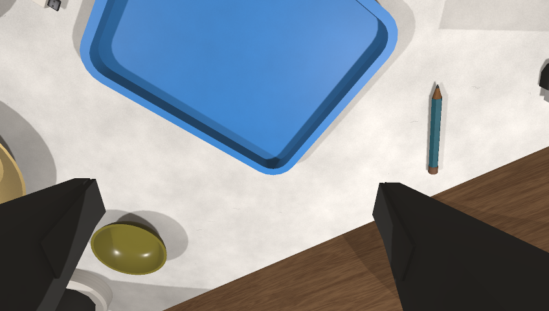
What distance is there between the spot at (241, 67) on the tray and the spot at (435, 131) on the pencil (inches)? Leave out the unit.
7
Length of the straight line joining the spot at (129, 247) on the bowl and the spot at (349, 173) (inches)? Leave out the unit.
10.3
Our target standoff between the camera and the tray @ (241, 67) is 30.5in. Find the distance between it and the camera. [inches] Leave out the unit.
10
